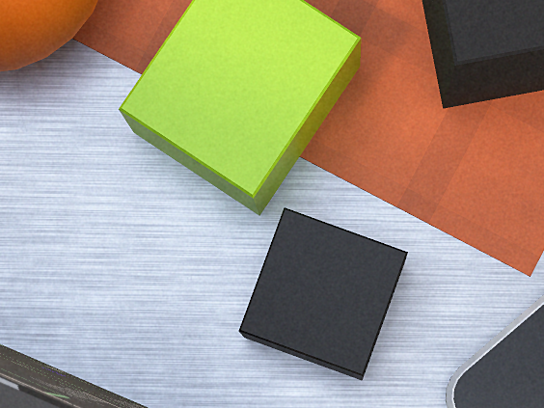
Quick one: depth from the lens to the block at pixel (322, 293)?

59.5 cm

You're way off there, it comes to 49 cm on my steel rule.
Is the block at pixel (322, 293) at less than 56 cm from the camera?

yes

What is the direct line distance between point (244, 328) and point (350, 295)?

2.4 cm

